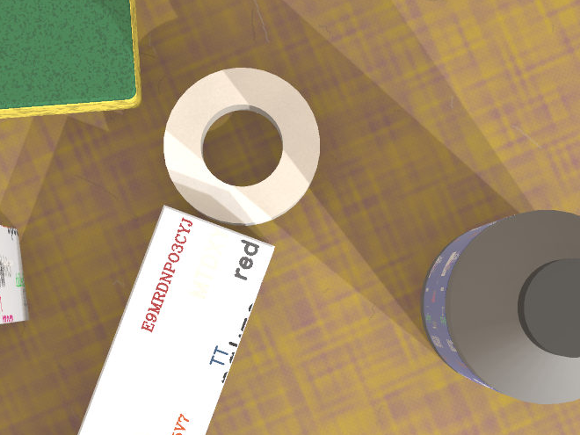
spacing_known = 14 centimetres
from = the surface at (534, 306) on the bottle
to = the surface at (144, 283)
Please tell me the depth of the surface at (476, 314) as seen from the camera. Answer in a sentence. The z-distance from the camera to the surface at (476, 314) is 42.3 centimetres.
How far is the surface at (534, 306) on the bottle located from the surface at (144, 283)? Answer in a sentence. Measured in 3D, the distance from the surface at (534, 306) on the bottle to the surface at (144, 283) is 14 centimetres.
